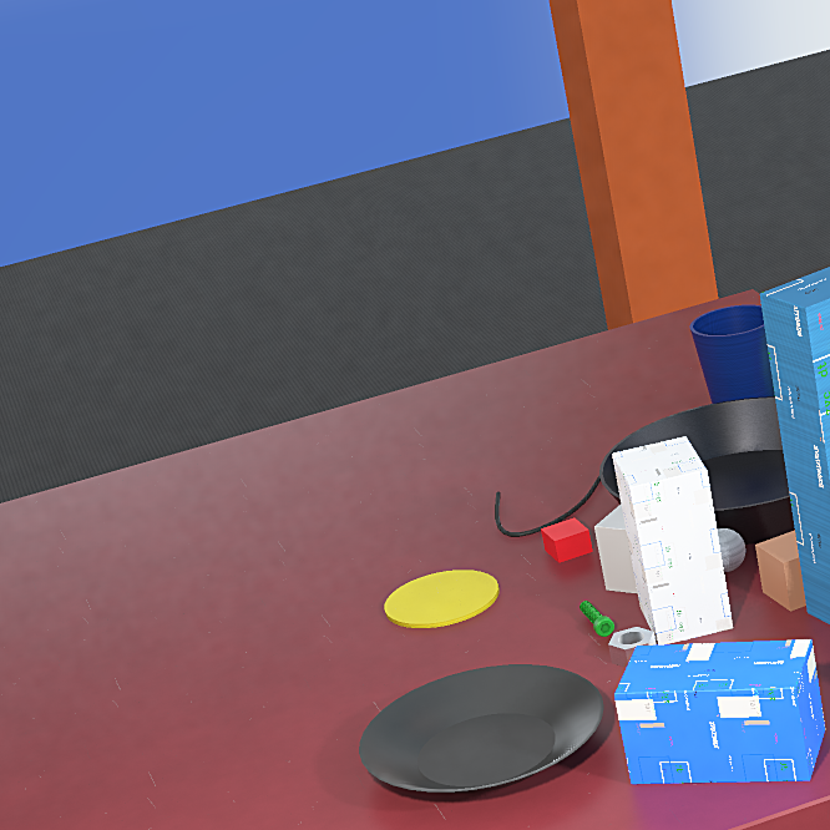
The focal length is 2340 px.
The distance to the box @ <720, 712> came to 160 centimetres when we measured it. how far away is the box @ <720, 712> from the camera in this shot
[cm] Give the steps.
Distance ≈ 160.0 cm (your figure)
No estimate is needed, so the answer is 160.0 cm.
